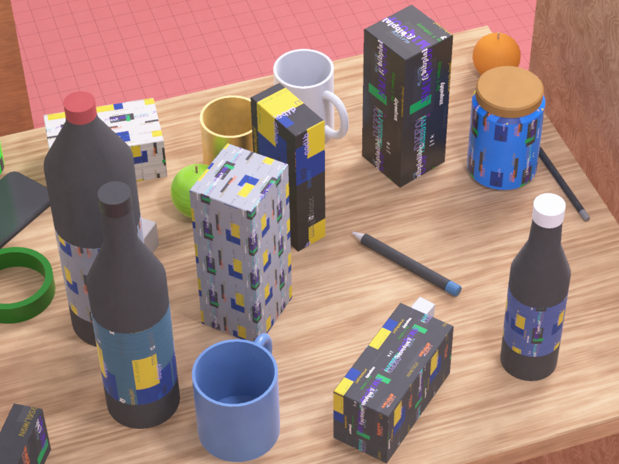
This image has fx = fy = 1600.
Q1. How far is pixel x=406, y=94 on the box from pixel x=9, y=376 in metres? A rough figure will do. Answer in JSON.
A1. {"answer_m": 0.5}

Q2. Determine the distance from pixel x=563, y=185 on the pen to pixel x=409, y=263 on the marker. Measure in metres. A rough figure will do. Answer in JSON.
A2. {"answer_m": 0.2}

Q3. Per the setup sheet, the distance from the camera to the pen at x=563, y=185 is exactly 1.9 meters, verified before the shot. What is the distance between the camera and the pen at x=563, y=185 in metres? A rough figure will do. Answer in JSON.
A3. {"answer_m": 1.9}

